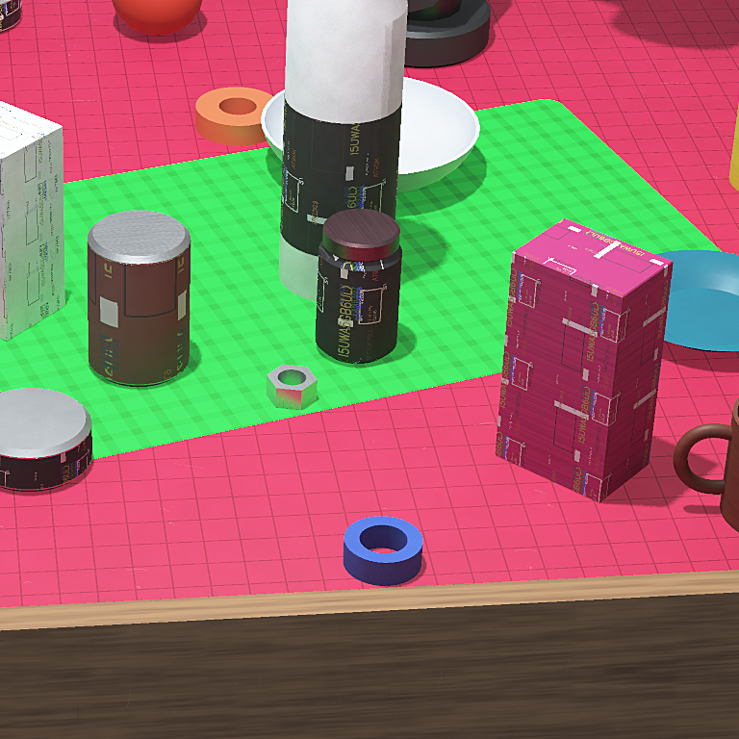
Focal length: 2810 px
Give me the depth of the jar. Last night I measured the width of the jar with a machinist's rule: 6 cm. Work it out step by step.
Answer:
Physical size = 6.0 cm (given)
Edges: (318, 284), (399, 288)
Size in pixels = sqrt((399 - 318)^2 + (288 - 284)^2) = 81 px
Depth = focal length * physical size / size in pixels = 2810 * 6.0 / 81 = 208.1 cm
